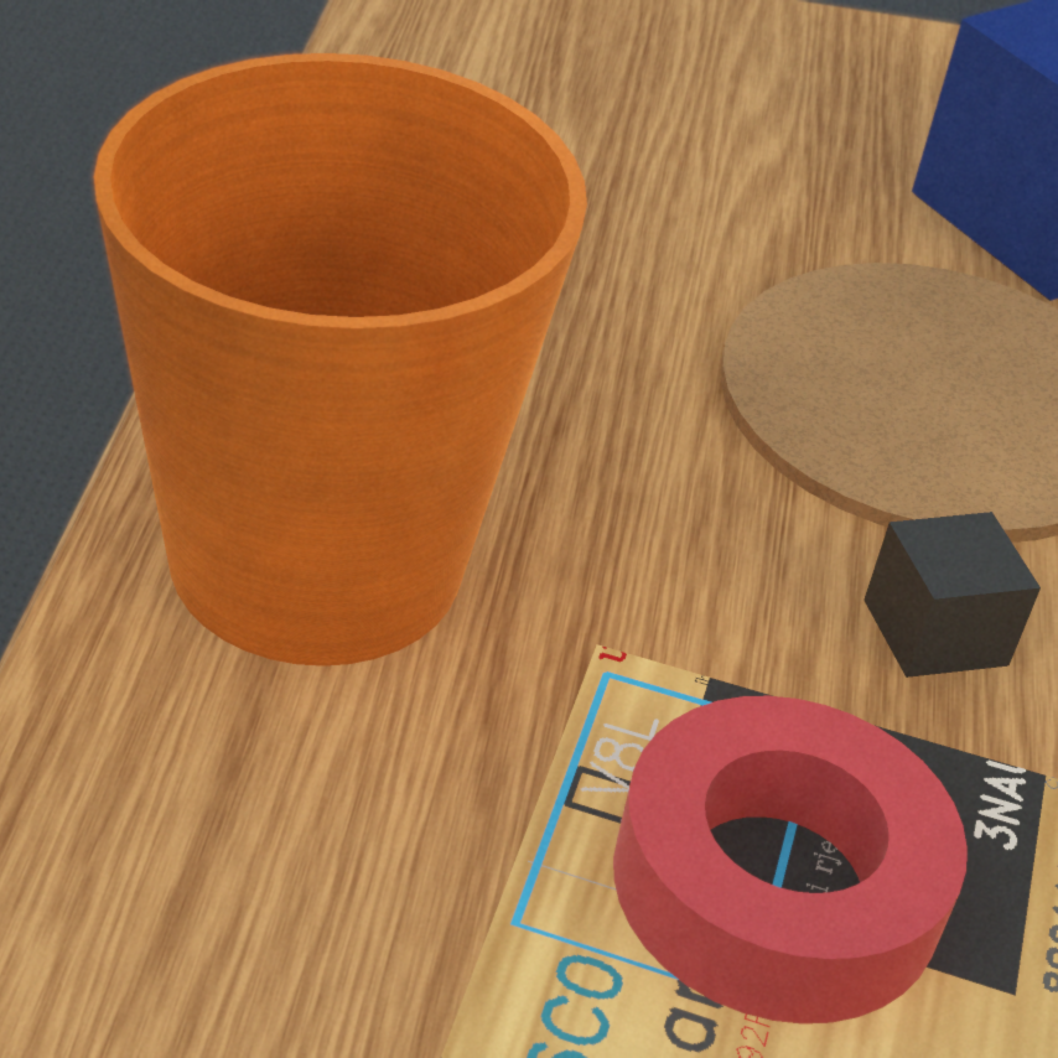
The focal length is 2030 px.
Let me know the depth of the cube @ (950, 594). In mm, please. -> 396
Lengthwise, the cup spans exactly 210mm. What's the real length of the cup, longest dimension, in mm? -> 210
